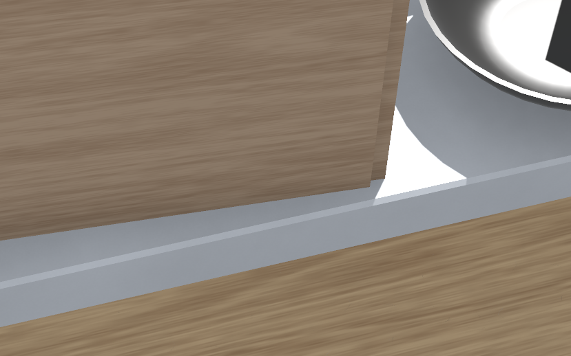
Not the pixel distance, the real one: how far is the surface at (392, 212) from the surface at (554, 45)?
approx. 126mm

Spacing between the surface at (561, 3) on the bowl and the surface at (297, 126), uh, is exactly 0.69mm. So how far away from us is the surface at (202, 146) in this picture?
approx. 550mm

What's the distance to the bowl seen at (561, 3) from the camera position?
approx. 672mm

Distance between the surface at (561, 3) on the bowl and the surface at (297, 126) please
0.69mm can't be right. It looks like about 188mm.

